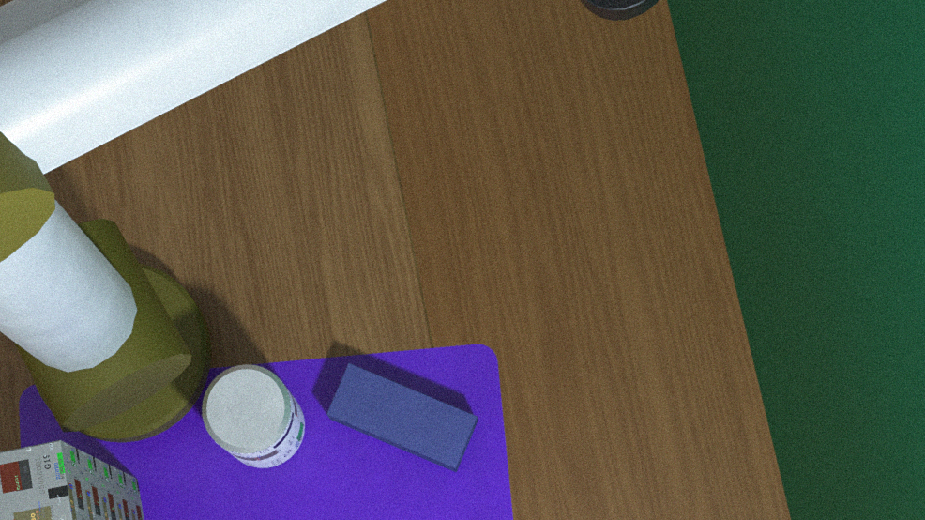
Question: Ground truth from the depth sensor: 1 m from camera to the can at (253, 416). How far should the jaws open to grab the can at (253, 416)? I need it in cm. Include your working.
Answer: Depth = 100.0 cm, as given
Opposite edges: (223, 447), (284, 386)
Span in pixels = sqrt((284 - 223)^2 + (447 - 386)^2) = 86 px
Focal length ≈ 1940 px
Real span = depth * span in pixels / focal length = 100.0 * 86 / 1940 = 4.4 cm
